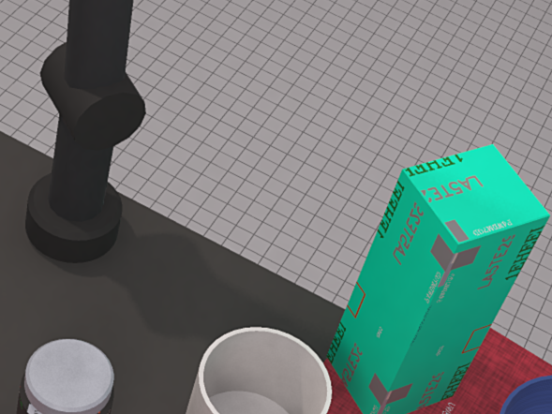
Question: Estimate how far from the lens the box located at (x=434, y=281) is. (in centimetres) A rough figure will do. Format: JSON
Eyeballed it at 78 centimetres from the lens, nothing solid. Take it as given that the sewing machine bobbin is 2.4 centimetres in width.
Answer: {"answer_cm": 88}

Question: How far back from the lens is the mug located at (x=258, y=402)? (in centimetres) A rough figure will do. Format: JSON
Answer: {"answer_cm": 99}

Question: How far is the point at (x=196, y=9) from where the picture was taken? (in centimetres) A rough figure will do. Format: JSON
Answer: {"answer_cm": 237}

